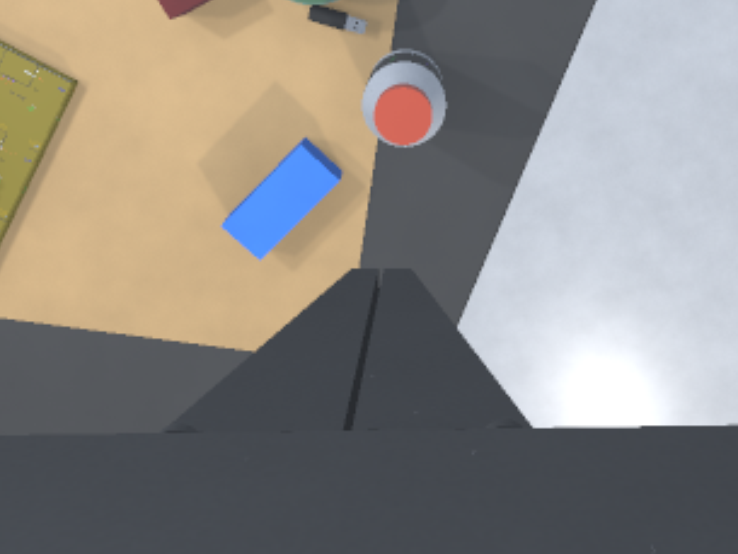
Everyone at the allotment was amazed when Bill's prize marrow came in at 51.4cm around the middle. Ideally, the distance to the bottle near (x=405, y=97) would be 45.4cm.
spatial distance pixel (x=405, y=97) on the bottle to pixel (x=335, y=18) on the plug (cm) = 10
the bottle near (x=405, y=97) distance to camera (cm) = 44.1
